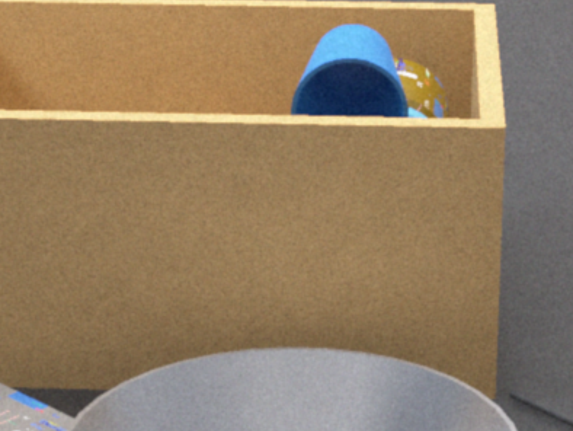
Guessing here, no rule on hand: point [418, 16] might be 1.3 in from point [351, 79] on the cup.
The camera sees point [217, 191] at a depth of 44.8 in.
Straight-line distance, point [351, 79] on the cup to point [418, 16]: 4.1 in.
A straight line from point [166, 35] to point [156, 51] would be 0.5 in long.
